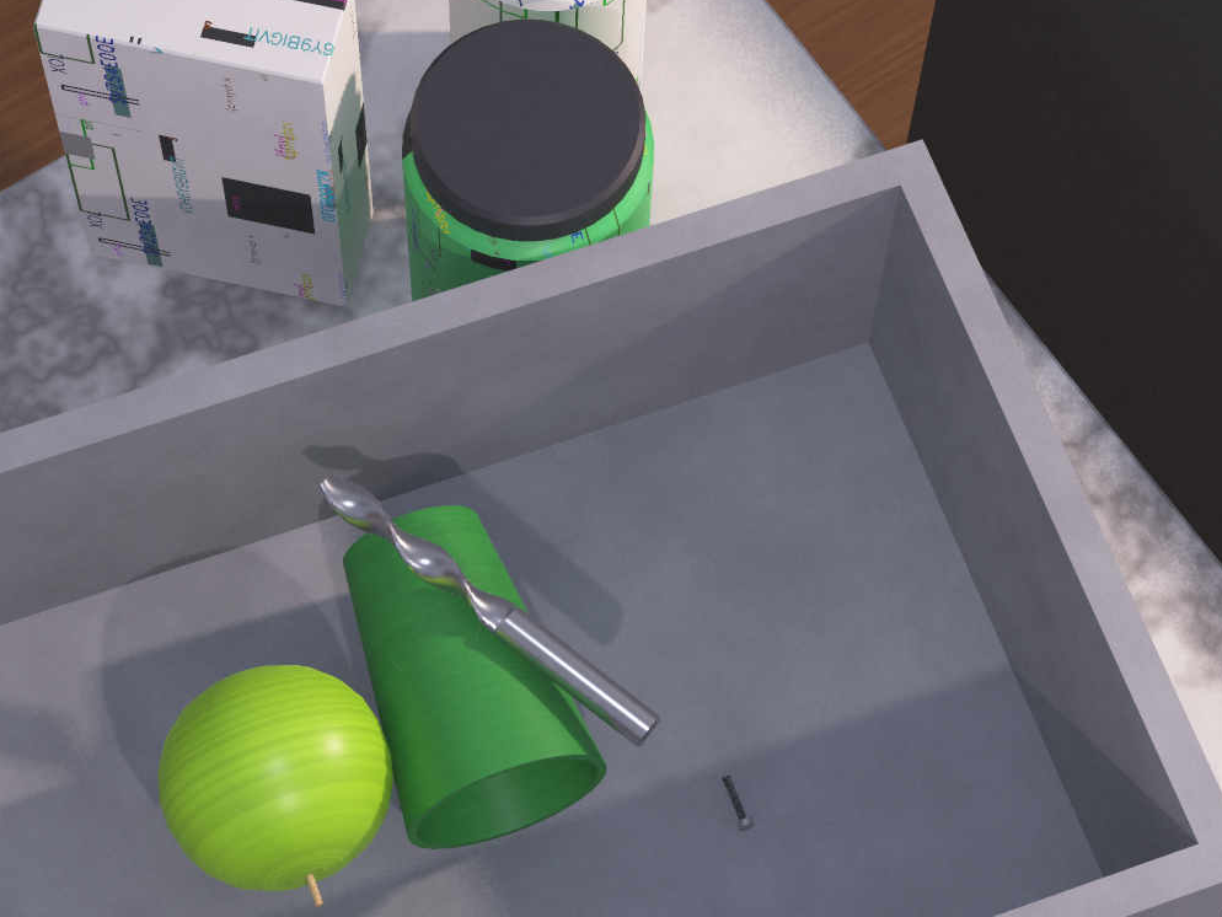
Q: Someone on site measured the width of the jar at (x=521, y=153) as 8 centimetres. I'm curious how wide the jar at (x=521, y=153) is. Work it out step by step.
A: True span ≈ 8.0 cm, as given
So the width is 8.0 cm.
